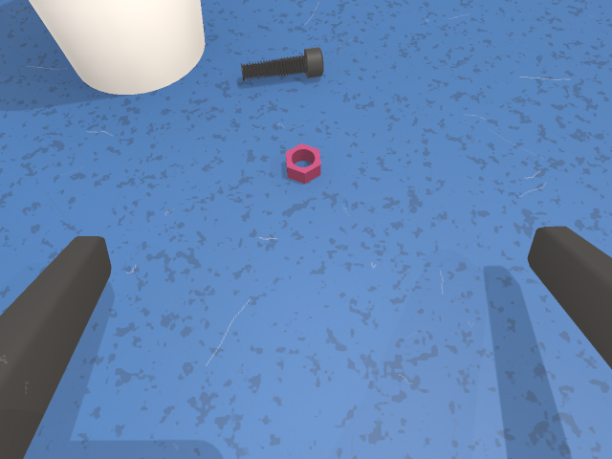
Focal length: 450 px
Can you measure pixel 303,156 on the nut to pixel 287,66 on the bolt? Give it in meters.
About 0.035m.

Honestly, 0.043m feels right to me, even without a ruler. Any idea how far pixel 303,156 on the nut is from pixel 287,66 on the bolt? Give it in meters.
About 0.035m.

